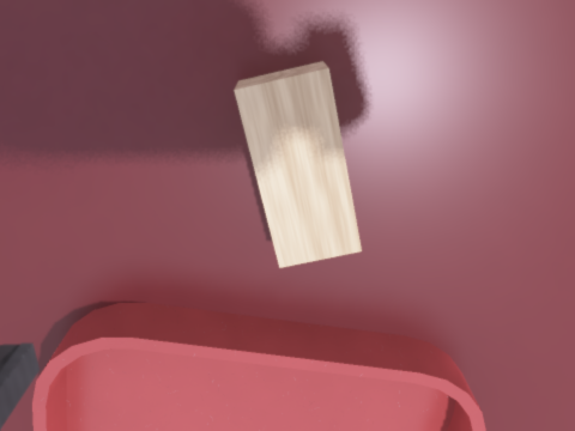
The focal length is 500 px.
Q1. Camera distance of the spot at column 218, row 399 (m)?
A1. About 0.27 meters

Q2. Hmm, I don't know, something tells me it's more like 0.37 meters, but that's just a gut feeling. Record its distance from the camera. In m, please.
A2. About 0.27 meters

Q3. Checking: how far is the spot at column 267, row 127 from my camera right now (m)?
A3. About 0.19 meters

